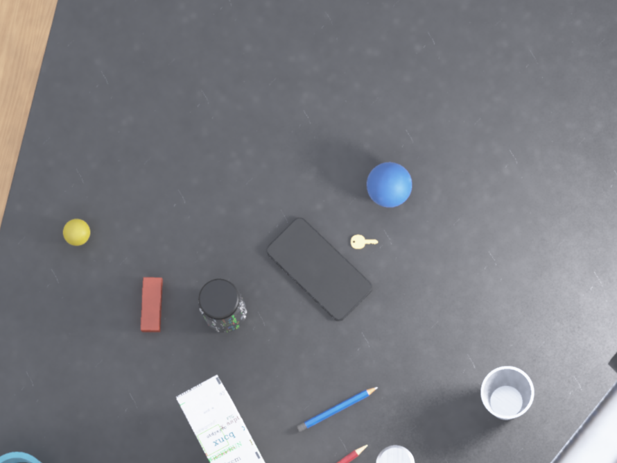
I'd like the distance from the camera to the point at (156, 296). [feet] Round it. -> 11
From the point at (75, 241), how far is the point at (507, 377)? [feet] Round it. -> 2
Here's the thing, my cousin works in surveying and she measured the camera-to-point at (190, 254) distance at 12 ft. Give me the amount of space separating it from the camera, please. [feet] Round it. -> 12
